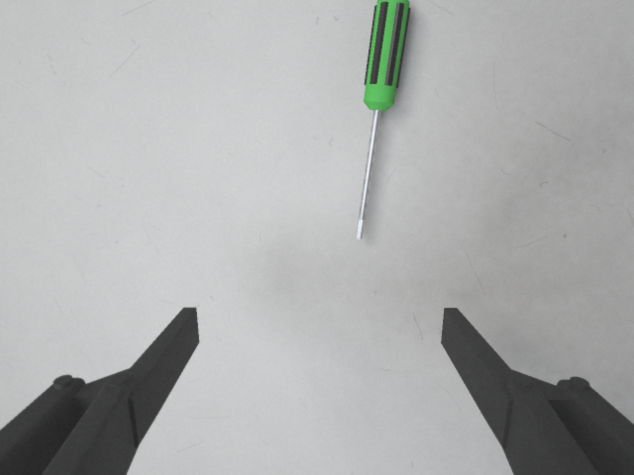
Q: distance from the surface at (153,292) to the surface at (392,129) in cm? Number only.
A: 17.6
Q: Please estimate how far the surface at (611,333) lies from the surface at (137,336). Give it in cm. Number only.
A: 26.6
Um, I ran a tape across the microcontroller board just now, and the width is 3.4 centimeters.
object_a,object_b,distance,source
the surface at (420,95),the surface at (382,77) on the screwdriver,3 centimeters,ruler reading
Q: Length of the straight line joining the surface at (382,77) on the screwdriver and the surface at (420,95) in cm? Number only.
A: 3
